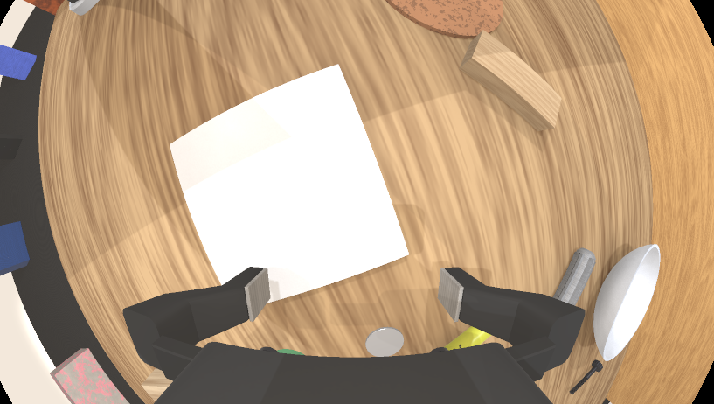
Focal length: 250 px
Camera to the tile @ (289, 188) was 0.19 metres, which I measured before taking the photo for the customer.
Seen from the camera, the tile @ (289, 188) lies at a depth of 0.19 metres.
